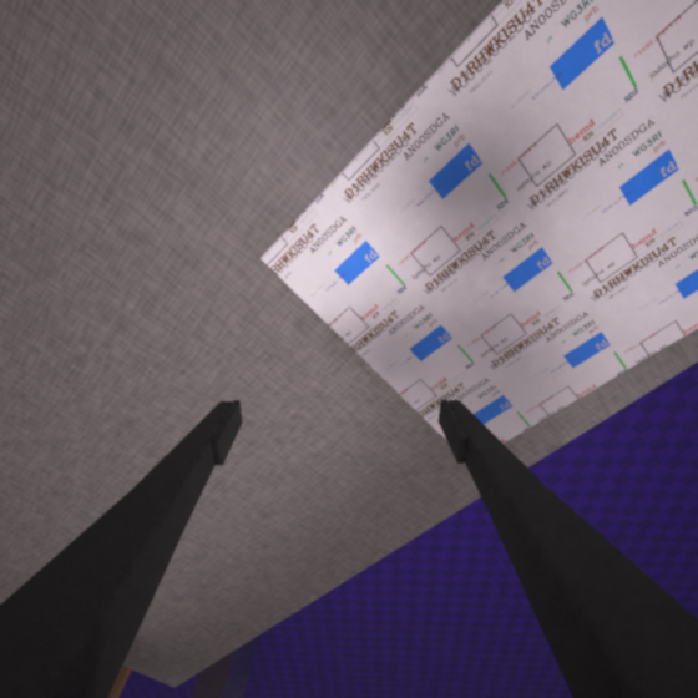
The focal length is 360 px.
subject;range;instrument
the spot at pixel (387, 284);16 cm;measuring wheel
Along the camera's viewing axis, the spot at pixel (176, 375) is 25.3 cm out.
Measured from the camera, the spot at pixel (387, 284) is 16 cm away.
